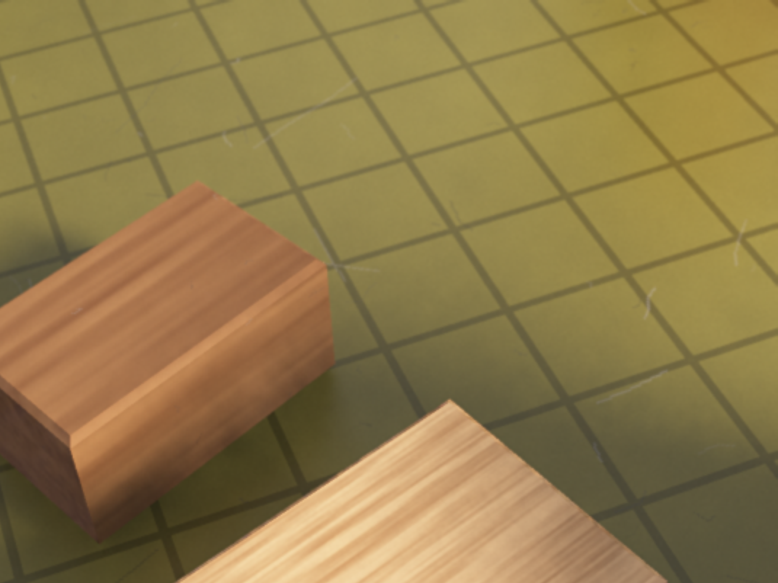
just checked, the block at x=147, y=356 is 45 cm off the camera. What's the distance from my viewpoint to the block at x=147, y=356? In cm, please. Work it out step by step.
Distance from the camera ≈ 45.0 cm (as stated)
There's nothing to calculate: the depth is 45.0 cm.
